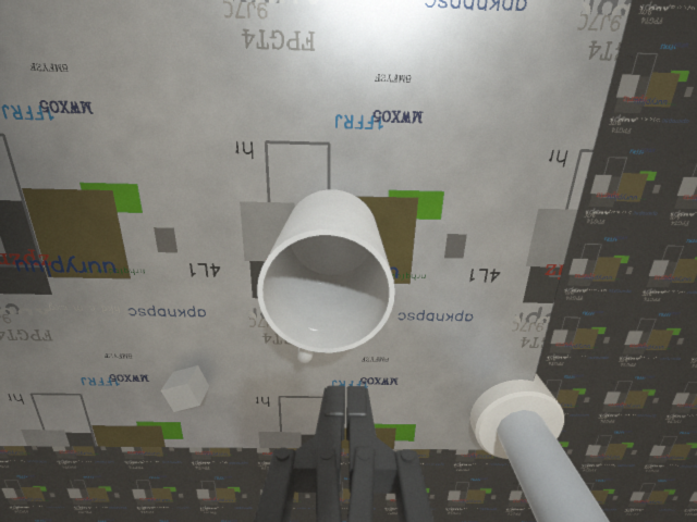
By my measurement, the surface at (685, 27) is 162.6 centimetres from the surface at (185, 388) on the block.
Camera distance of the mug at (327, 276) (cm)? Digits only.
34.5
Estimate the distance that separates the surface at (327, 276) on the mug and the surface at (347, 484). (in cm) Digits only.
181.4
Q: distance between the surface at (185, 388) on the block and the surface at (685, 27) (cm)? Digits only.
162.6
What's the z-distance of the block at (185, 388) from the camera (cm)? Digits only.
36.5
